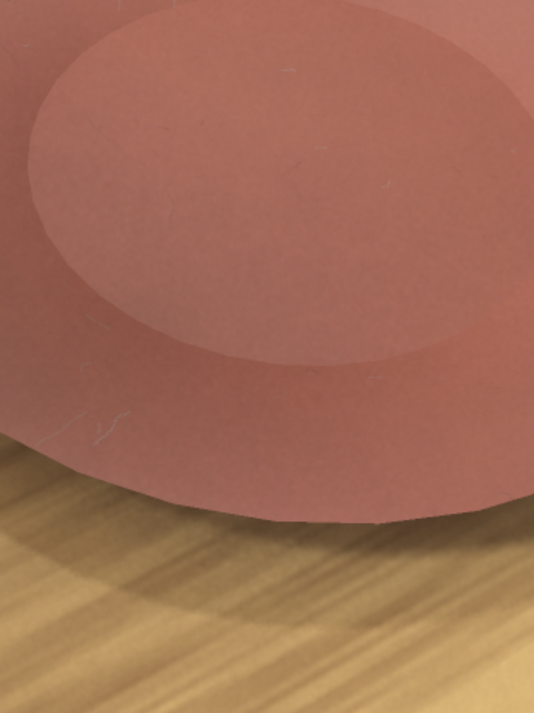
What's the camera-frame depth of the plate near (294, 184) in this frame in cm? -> Around 31.1 cm
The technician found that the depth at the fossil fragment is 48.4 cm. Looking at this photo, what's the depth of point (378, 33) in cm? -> Around 34.1 cm
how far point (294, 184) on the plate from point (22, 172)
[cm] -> Around 5.1 cm
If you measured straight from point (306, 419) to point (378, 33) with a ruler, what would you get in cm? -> Around 10.6 cm
